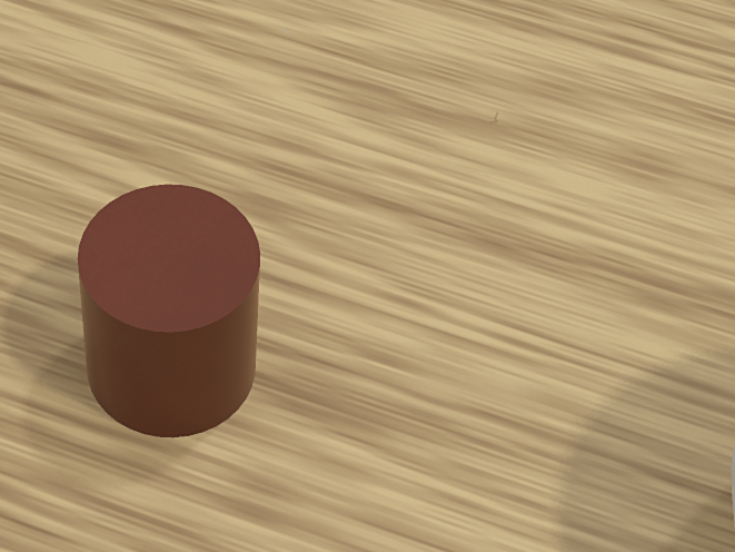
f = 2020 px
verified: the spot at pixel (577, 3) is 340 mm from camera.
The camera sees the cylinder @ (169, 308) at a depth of 266 mm.
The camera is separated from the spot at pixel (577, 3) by 340 mm.
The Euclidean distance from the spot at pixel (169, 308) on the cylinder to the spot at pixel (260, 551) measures 37 mm.
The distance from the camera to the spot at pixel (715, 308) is 305 mm.
